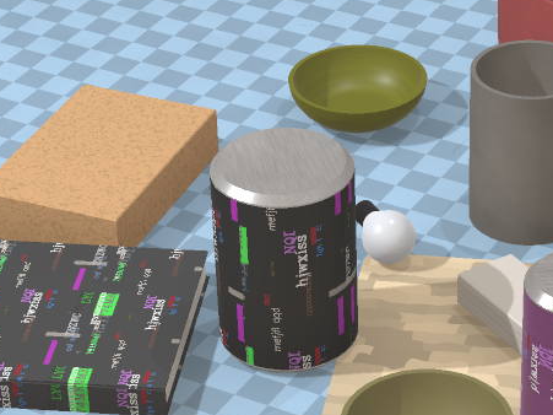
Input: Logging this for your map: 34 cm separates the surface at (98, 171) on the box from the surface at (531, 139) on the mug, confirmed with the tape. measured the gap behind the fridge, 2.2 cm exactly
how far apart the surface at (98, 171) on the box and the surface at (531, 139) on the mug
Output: 34 cm
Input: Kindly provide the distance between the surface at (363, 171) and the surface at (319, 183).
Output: 29.9 cm
